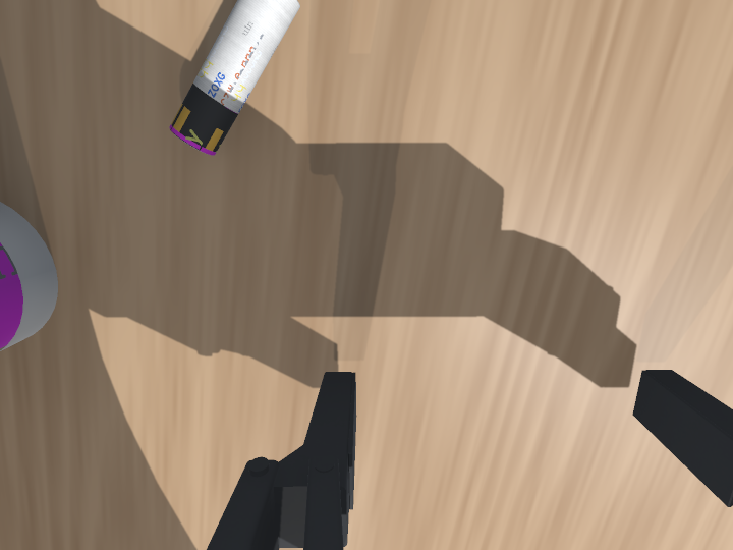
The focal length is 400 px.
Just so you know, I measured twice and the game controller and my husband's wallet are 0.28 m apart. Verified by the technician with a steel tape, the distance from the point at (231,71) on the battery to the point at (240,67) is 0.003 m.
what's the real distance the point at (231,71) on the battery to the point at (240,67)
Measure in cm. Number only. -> 0.3
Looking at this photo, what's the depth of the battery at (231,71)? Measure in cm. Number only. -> 12
